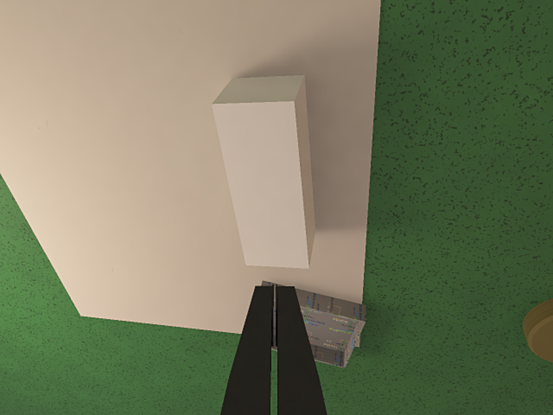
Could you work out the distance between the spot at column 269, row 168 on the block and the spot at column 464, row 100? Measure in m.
0.16
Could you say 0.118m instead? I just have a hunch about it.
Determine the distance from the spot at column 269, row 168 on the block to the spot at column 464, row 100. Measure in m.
0.16
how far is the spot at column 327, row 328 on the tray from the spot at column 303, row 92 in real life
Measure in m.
0.305
